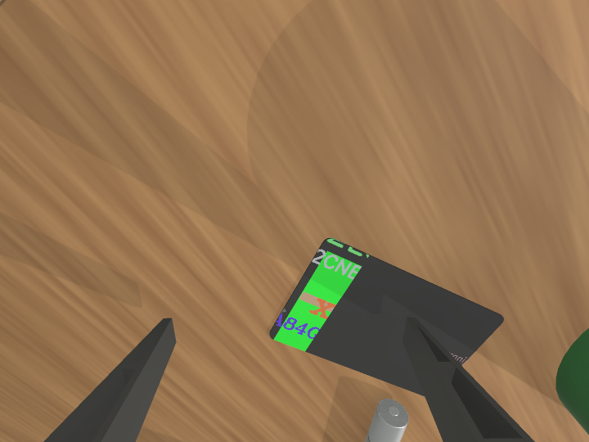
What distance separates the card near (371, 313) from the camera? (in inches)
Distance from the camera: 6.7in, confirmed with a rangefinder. The distance from the camera to the card near (371, 313) is 6.7in.
